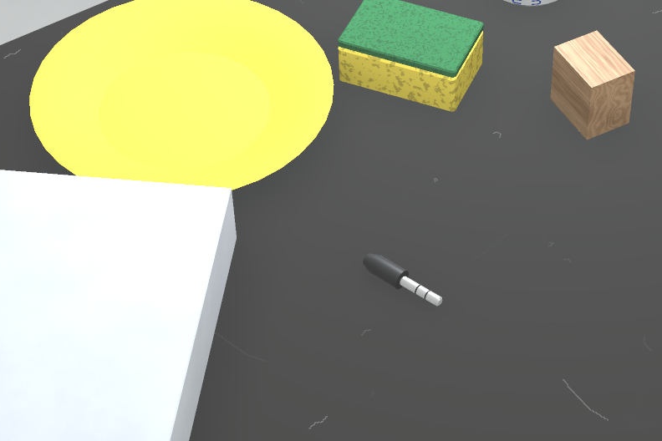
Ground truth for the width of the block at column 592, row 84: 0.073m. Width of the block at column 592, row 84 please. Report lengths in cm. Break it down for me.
Actual size ≈ 7.3 cm, as given
So the width is 7.3 cm.
